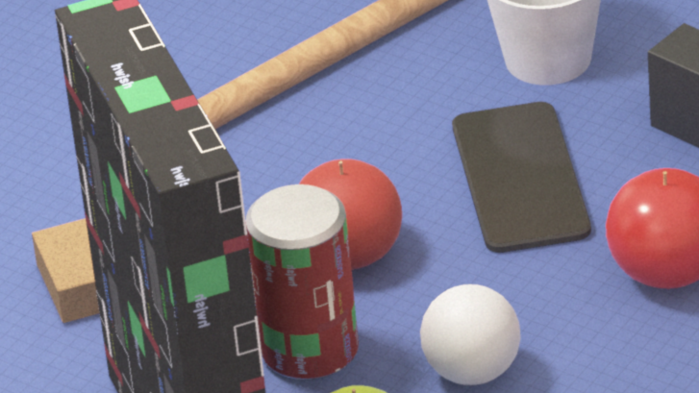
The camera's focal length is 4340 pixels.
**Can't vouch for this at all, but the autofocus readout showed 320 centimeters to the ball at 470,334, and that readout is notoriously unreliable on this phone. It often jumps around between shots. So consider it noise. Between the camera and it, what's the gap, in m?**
2.85

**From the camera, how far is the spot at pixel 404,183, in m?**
3.07

